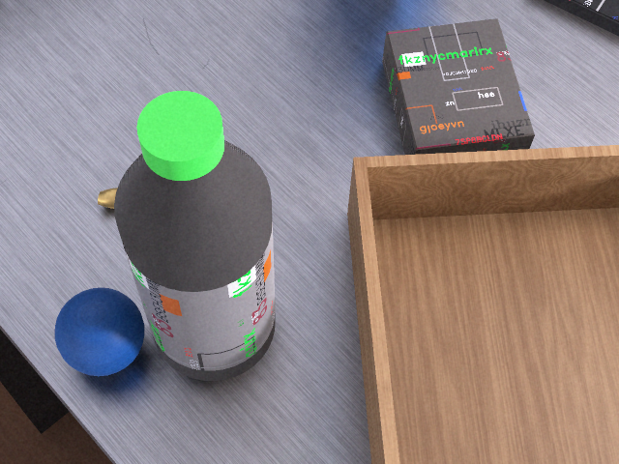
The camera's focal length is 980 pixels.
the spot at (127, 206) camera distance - 38 centimeters
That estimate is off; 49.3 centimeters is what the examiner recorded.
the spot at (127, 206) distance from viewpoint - 49.3 centimeters
